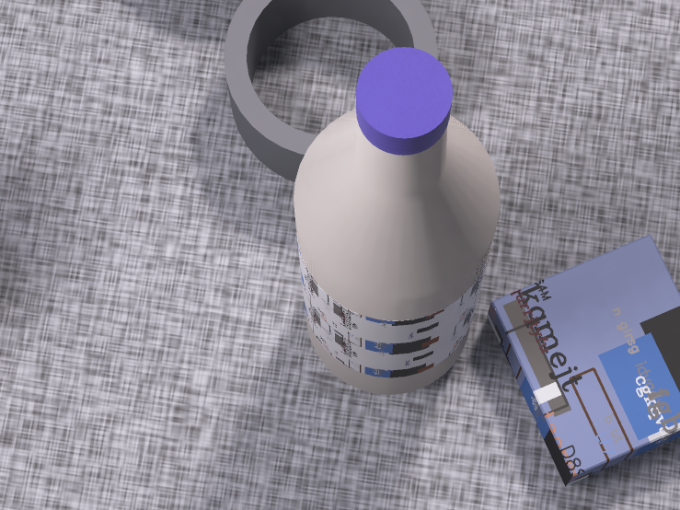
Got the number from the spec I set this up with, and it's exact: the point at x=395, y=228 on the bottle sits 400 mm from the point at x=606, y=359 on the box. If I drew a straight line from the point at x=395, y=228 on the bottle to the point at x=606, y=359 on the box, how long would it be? 400 mm
